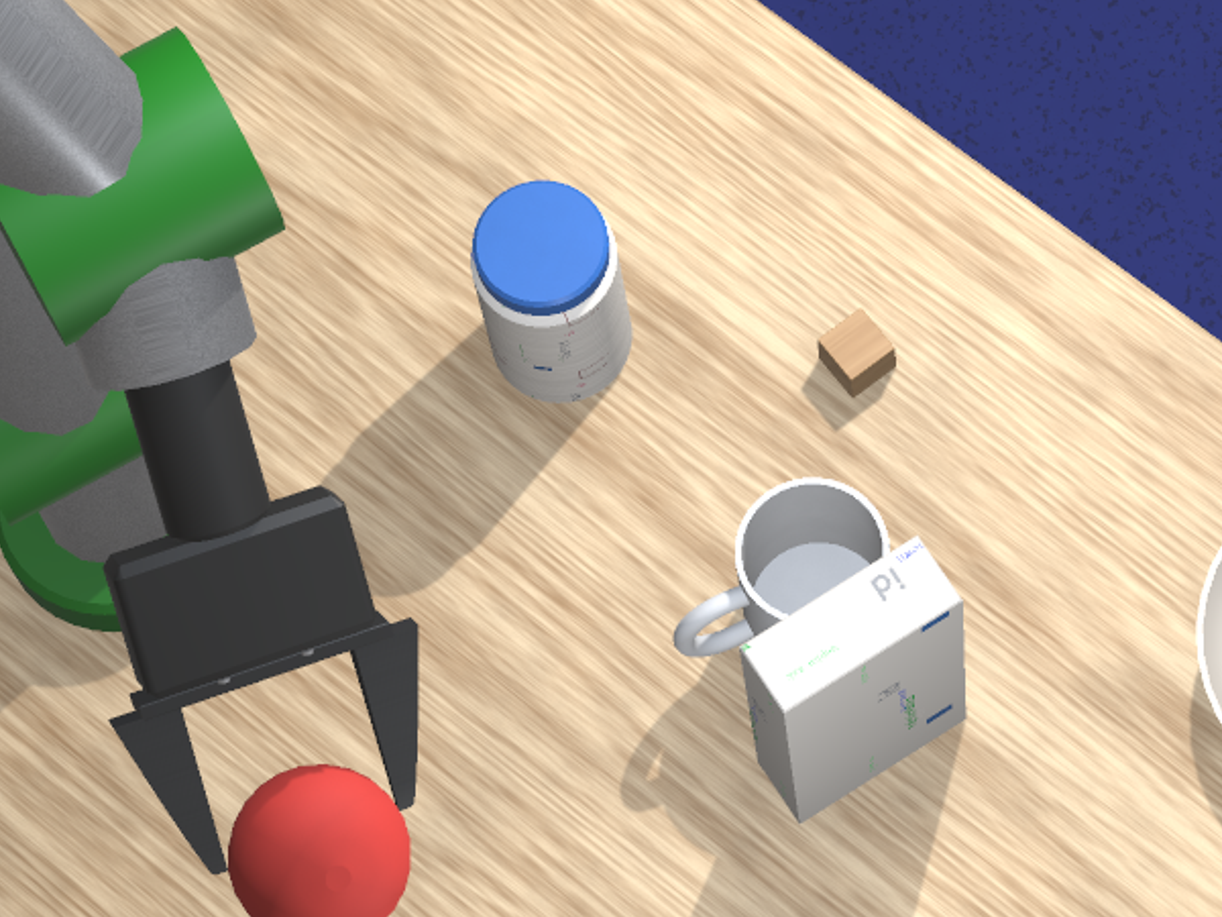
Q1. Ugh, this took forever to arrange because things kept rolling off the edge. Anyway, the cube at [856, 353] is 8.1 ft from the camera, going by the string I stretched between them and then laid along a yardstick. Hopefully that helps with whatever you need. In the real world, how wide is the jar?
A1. 0.2 ft

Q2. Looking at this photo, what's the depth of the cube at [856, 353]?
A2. 8.1 ft

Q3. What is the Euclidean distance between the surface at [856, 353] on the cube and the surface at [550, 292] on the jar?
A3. 0.6 ft

